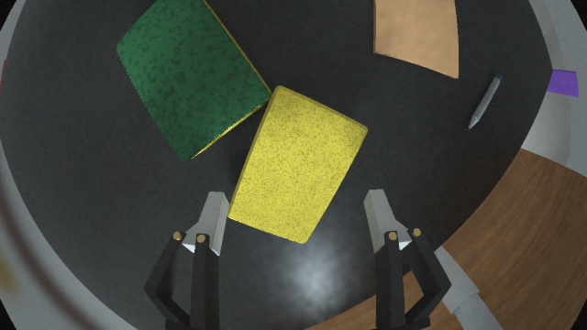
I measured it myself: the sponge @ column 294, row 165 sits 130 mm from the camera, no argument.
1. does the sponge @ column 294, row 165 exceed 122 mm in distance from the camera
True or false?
true
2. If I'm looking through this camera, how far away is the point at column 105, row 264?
~215 mm
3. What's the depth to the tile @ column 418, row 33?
~126 mm
